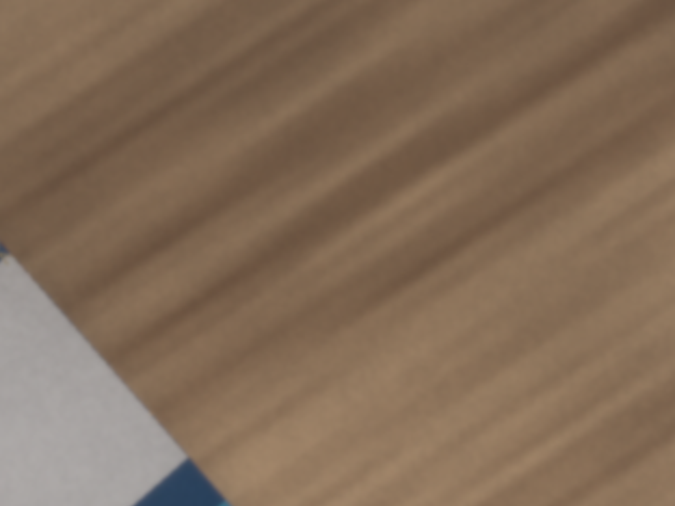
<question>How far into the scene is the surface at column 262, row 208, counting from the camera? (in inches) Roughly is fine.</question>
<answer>The camera is 6 inches from the surface at column 262, row 208.</answer>
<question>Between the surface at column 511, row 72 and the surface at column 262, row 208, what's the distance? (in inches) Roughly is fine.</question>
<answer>It comes to 1 inch.</answer>
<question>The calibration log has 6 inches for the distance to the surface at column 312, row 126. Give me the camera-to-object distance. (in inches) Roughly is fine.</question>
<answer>It's 6 inches away.</answer>
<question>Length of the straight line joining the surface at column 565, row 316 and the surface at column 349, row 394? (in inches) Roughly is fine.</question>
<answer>1 inch</answer>
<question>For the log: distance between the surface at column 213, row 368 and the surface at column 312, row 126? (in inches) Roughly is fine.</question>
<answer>Straight line: 1 inch.</answer>
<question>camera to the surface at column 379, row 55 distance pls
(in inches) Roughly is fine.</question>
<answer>It's 6 inches away.</answer>
